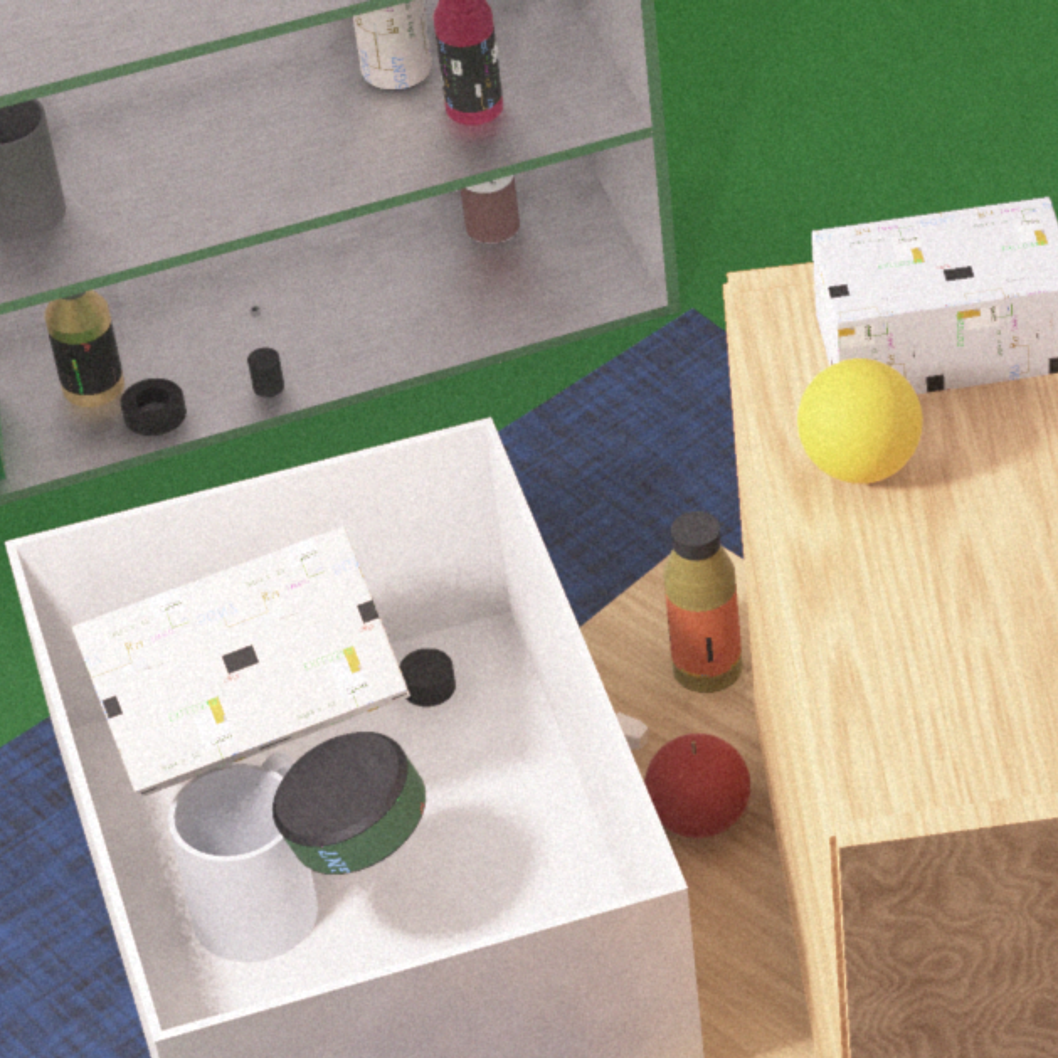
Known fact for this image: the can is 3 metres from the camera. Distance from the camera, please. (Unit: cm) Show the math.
Distance from the camera ≈ 300.0 cm (as stated)
Answer: 300.0 cm
